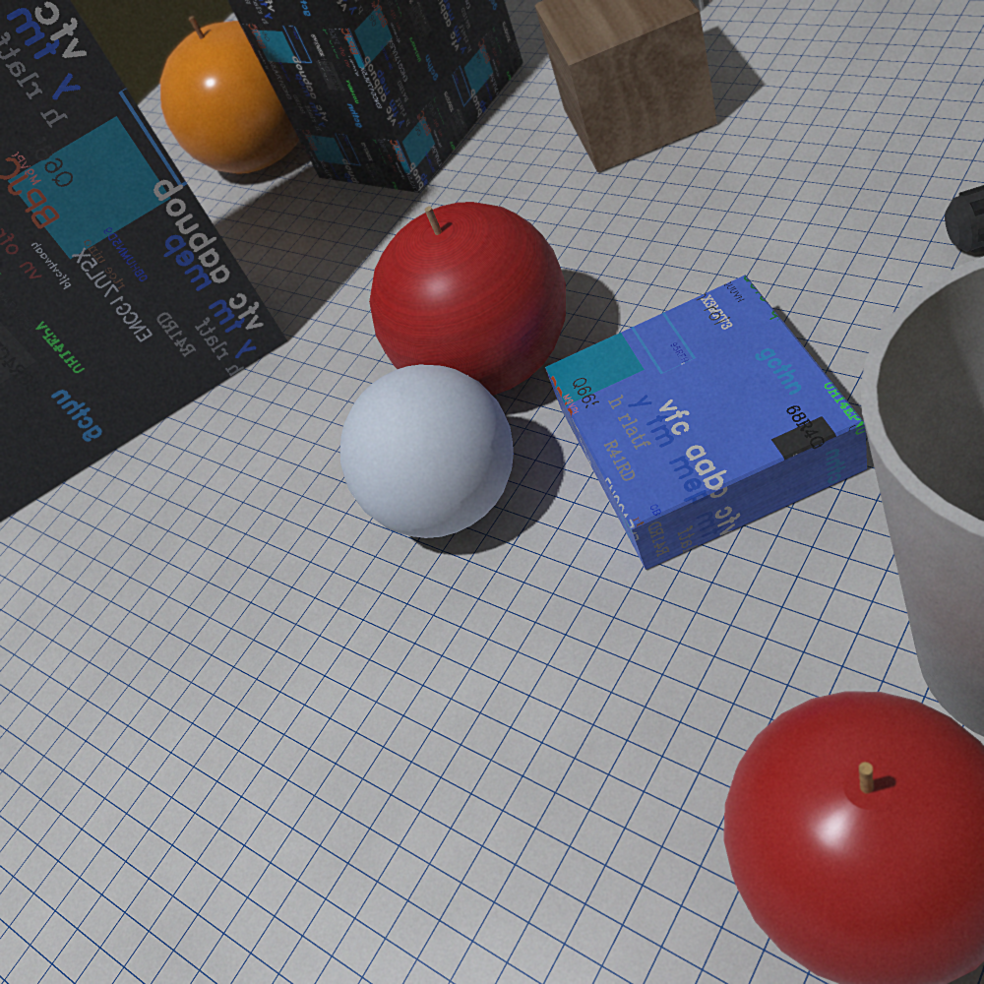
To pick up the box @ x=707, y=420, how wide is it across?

That'd be about 0.076 meters.

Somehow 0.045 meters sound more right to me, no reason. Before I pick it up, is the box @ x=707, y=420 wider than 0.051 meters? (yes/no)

Yes

